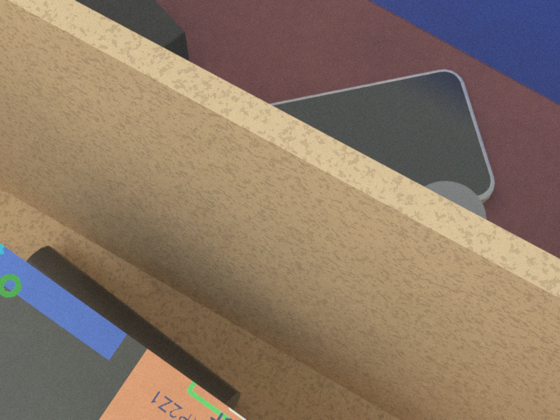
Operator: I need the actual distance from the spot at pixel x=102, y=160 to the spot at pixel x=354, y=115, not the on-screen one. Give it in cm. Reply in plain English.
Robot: A straight line from the spot at pixel x=102, y=160 to the spot at pixel x=354, y=115 would be 17.2 cm long.
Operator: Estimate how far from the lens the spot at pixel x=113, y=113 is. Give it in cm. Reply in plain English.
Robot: The depth at the spot at pixel x=113, y=113 is 40.9 cm.
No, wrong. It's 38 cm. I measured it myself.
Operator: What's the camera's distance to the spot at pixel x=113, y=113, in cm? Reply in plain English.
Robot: The range from the camera to the spot at pixel x=113, y=113 is 38 cm.
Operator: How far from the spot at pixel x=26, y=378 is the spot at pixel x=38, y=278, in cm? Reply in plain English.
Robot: The vector from the spot at pixel x=38, y=278 to the spot at pixel x=26, y=378 has a length of 3 cm.
